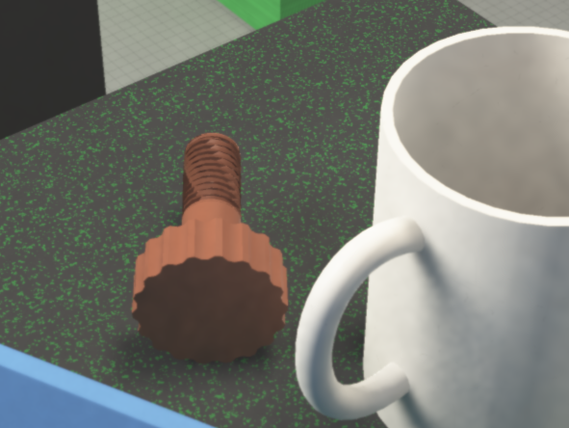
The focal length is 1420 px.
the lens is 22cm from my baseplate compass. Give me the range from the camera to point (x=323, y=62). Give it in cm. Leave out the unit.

57.6

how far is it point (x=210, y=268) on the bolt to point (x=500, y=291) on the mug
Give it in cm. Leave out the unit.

9.6

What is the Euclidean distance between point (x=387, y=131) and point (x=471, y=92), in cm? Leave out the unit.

5.7

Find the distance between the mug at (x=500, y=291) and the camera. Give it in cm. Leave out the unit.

37

